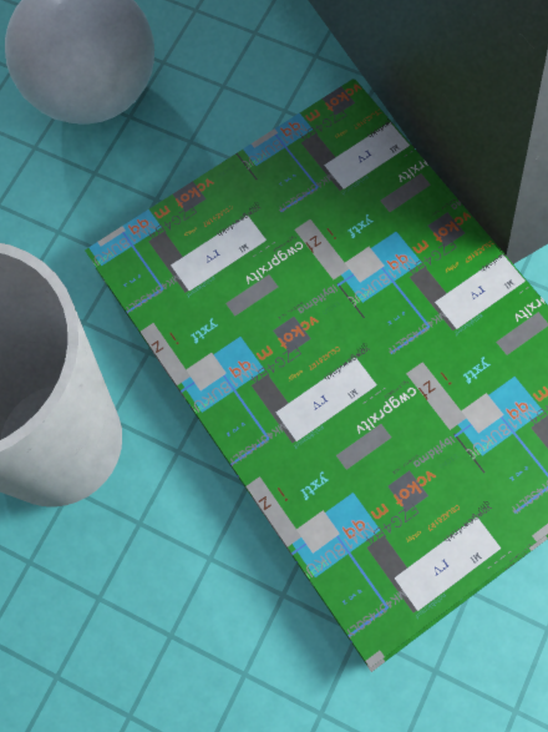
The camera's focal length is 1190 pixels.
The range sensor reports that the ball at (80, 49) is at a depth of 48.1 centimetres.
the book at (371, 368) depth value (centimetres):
46.5
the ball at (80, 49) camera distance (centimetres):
48.1
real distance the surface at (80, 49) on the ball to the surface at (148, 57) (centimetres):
3.4
